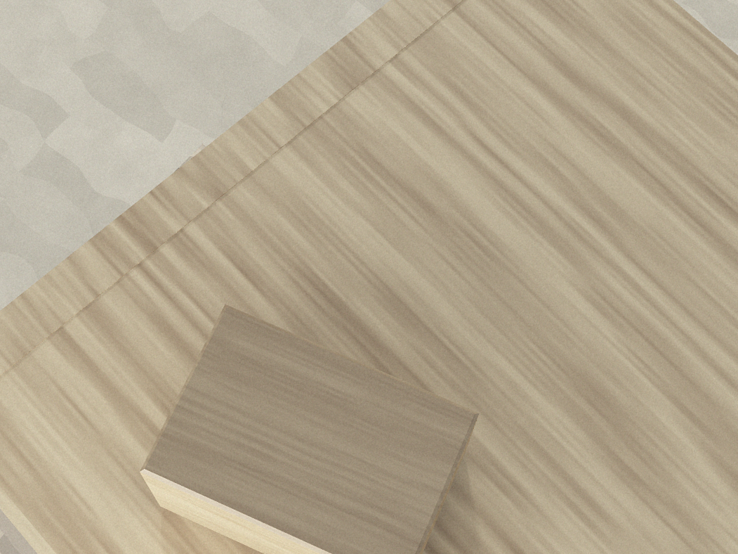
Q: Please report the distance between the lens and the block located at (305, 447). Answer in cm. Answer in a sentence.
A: The camera sees the block located at (305, 447) at a depth of 35.7 cm.
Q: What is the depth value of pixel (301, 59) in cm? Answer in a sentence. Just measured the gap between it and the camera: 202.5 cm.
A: In camera coordinates, pixel (301, 59) has a depth of 202.5 cm.
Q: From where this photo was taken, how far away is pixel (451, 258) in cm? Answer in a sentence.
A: The camera sees pixel (451, 258) at a depth of 42.8 cm.
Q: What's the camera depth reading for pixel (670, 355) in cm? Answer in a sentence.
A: Measured from the camera, pixel (670, 355) is 41.8 cm away.
